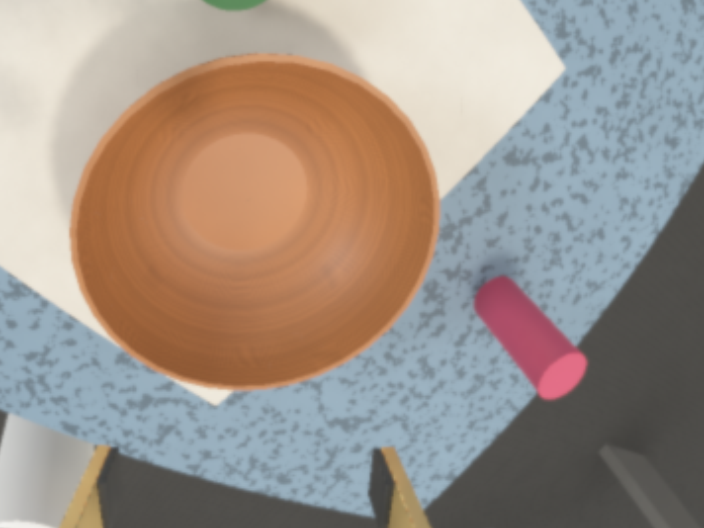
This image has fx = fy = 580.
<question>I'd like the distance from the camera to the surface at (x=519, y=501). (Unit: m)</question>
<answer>The depth is 1.854 m.</answer>
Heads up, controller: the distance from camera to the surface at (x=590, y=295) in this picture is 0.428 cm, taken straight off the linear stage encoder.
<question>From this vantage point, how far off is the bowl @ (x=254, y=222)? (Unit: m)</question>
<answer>Maybe 0.308 m.</answer>
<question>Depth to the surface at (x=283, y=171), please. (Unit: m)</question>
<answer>The camera is 0.298 m from the surface at (x=283, y=171).</answer>
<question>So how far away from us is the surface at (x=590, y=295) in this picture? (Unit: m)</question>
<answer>0.428 cm can't be right. It looks like about 0.428 m.</answer>
